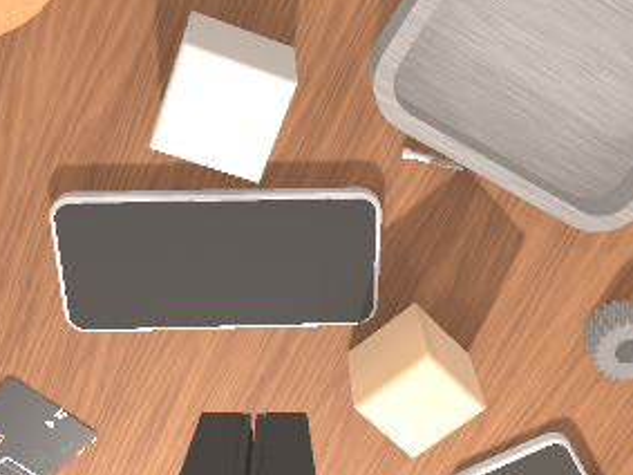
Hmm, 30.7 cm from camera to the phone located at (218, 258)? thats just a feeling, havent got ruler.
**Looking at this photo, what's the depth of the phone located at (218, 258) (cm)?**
40.2 cm

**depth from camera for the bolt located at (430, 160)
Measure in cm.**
38.9 cm

